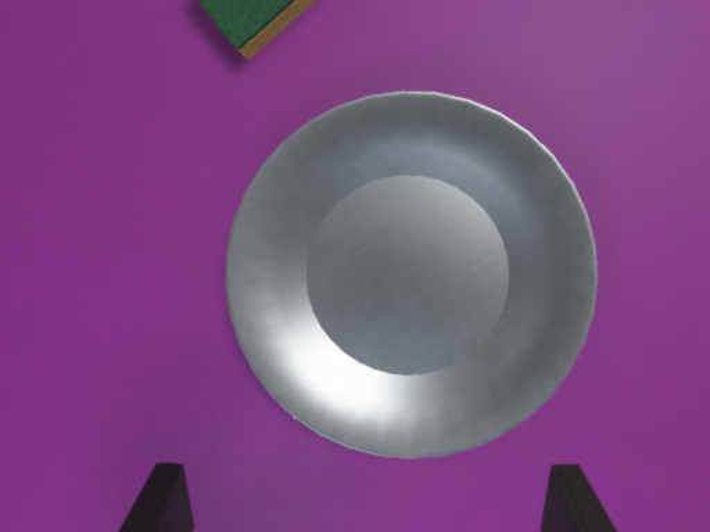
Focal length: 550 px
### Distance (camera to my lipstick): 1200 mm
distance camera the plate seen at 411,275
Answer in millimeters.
About 385 mm from the camera.

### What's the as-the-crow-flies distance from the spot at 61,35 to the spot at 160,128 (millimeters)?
It comes to 96 mm.

